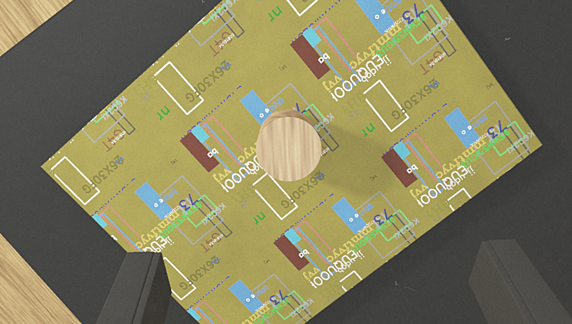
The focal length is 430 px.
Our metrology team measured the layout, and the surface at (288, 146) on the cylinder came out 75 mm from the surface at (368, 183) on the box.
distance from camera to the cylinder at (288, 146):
238 mm
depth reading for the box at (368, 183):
285 mm
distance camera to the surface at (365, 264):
299 mm
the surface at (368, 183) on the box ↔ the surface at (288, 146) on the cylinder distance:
75 mm
